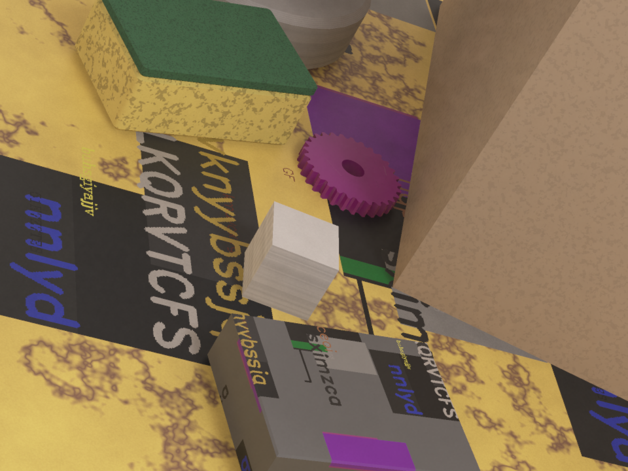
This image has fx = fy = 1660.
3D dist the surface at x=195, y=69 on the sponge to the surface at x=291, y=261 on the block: 4.4 in
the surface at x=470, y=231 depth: 29.3 in
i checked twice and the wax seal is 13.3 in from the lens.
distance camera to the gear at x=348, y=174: 31.8 in
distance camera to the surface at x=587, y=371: 30.6 in
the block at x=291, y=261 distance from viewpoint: 27.5 in
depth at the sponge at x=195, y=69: 29.7 in
